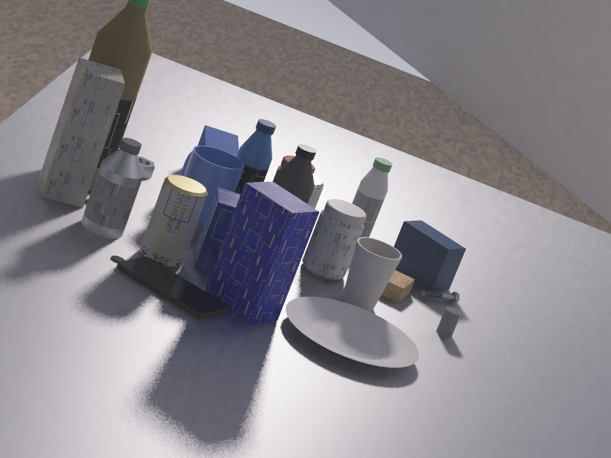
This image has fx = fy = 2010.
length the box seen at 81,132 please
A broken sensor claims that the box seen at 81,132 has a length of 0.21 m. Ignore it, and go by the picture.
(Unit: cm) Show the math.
Depth ≈ 299.3 cm
Edges: (58, 201), (104, 64)
Span in the image = √((104 - 58)² + (201 - 64)²) = 145 px
Physical span = depth · span in the image / focal length = 299.3 · 145 / 2010 = 21.6 cm
